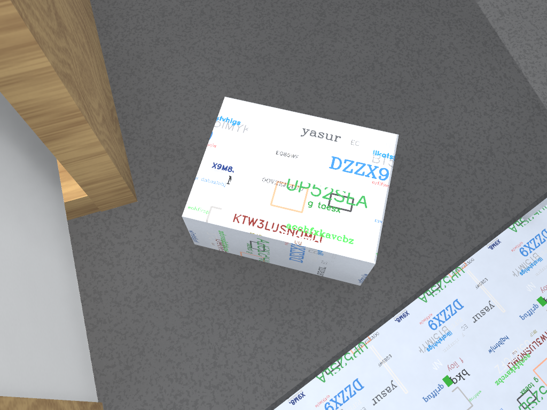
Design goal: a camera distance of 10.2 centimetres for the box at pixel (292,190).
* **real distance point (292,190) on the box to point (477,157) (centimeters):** 10.5
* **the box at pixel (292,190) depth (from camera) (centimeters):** 19
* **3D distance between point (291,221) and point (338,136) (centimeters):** 4.2
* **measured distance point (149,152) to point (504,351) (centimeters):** 105.7
